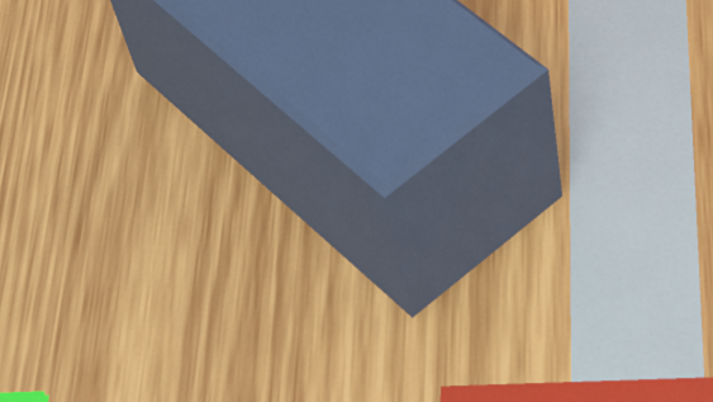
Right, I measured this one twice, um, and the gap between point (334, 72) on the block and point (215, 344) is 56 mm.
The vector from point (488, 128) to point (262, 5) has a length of 49 mm.
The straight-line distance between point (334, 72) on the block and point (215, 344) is 56 mm.
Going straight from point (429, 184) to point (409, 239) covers 11 mm.
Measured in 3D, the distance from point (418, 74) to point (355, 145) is 18 mm.
